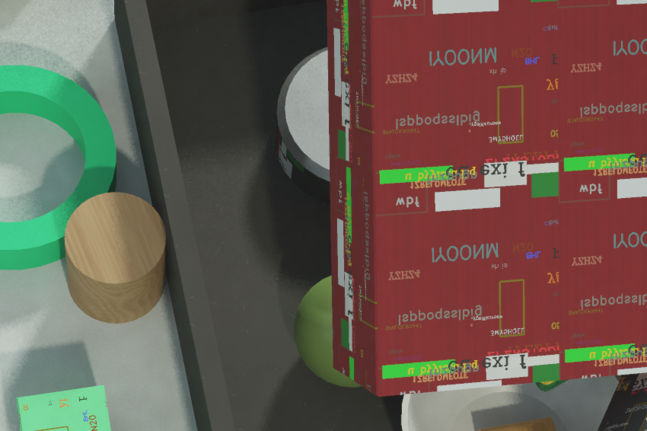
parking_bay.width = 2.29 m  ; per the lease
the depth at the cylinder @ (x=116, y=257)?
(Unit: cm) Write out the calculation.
Real size ≈ 4.9 cm
Endpoints: (65, 257), (165, 257)
Size in pixels = 165 − 65 = 100 px
Focal length ≈ 2610 px
Distance = focal length × real size ÷ size in pixels = 2610 × 4.9 ÷ 100 = 127.9 cm
